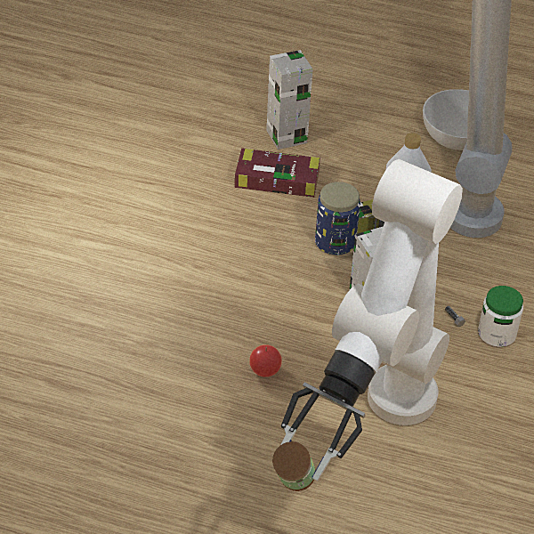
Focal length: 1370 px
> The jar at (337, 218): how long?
0.15 metres
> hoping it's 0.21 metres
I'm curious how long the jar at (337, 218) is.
0.15 metres
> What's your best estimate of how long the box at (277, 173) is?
0.17 metres
